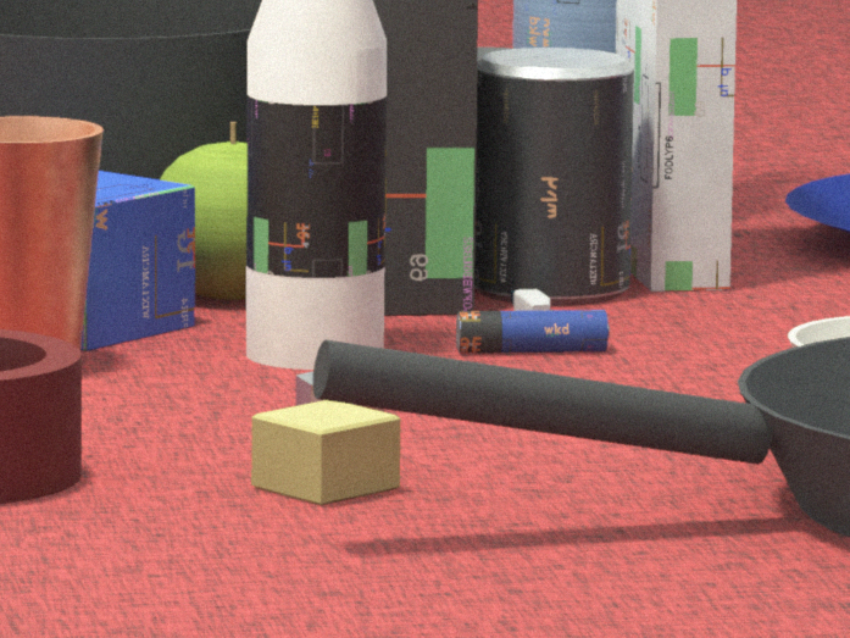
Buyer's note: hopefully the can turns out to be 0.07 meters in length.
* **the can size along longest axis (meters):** 0.12
